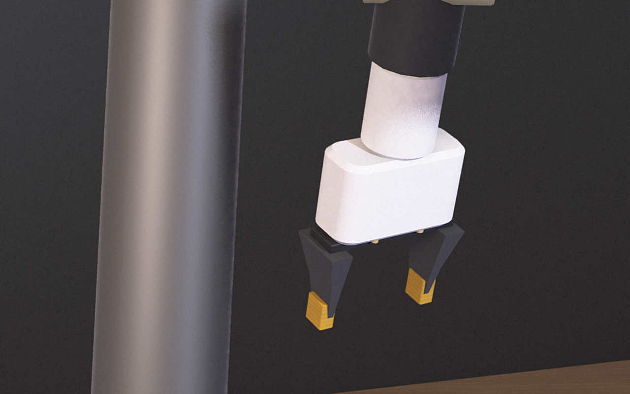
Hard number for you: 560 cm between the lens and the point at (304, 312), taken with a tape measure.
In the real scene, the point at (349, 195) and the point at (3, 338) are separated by 421 cm, point to point.
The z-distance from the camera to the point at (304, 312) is 560 cm.
